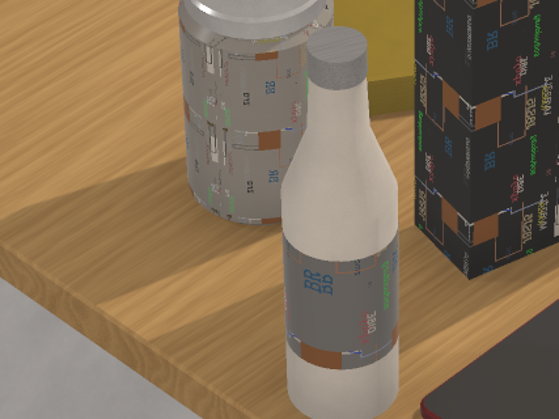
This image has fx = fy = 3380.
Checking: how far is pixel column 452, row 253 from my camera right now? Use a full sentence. The range from the camera to pixel column 452, row 253 is 1.89 m.
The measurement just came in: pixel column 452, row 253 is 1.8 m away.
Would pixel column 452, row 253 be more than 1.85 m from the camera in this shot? No
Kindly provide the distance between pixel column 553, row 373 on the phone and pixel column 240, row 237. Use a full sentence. A string stretched from pixel column 553, row 373 on the phone to pixel column 240, row 237 would measure 0.2 m.
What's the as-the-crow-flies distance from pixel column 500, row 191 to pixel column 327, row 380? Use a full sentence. Taking depth into account, pixel column 500, row 191 and pixel column 327, row 380 are 0.15 m apart.
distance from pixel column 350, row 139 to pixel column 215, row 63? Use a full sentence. Taking depth into account, pixel column 350, row 139 and pixel column 215, row 63 are 0.17 m apart.
